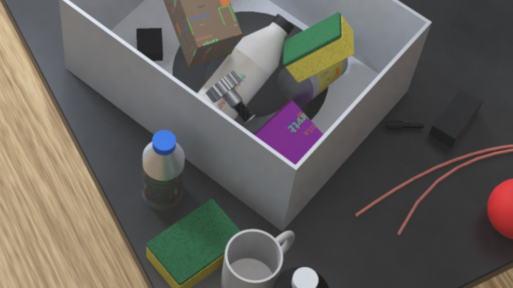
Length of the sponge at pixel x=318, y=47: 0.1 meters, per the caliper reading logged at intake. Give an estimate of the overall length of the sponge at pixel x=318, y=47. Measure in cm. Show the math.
Real size = 10.0 cm (your figure)
So the length is 10.0 cm.
